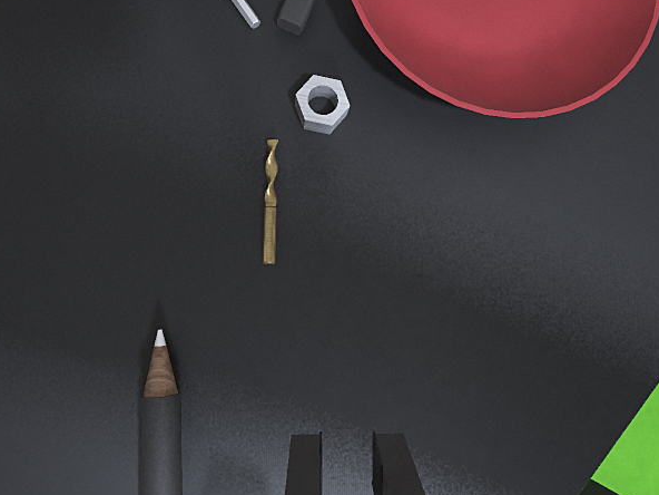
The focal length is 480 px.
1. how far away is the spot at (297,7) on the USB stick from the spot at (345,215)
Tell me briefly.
Around 0.117 meters, point to point.
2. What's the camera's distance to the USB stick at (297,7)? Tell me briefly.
About 0.262 meters.
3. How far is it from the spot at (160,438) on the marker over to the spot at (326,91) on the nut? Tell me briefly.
Around 0.195 meters.
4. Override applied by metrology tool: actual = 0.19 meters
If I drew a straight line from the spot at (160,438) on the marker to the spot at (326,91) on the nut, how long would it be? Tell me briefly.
Straight line: 0.19 meters.
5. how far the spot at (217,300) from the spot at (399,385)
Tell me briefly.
0.104 meters
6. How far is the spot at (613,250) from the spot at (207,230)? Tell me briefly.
It comes to 0.225 meters.
